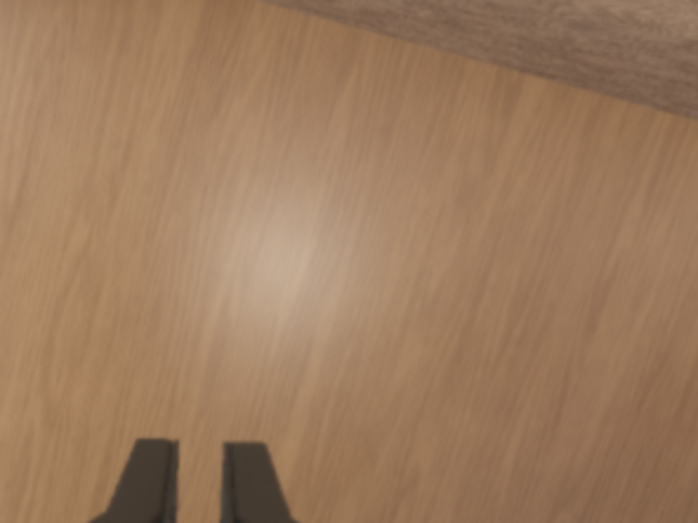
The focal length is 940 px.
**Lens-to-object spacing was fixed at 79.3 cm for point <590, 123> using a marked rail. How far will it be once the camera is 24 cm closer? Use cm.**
55.3 cm.

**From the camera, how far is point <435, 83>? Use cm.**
77.2 cm.

